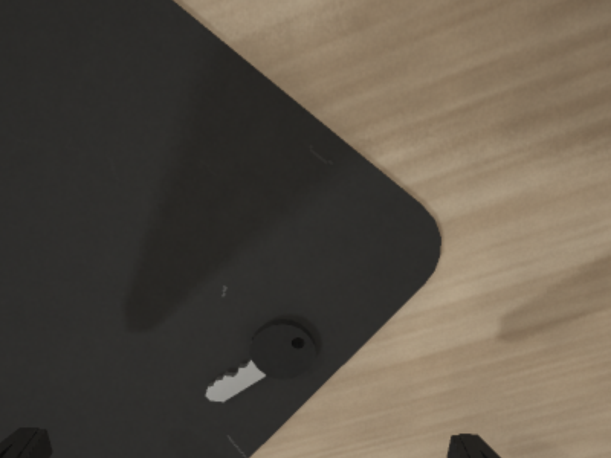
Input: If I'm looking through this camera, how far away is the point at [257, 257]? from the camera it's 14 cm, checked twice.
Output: Using the given value, 14 cm.
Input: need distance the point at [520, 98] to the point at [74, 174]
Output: Straight line: 12.3 cm.
